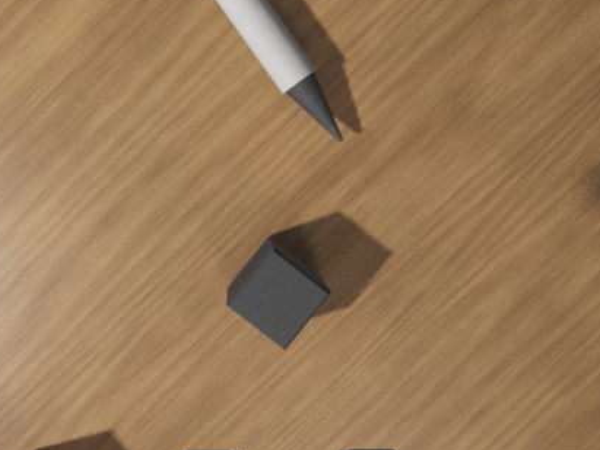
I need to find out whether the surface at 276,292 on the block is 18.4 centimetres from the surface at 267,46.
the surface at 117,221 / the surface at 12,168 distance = 4.6 centimetres
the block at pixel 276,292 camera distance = 21 centimetres
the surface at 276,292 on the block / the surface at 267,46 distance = 8.9 centimetres
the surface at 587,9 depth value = 23.6 centimetres
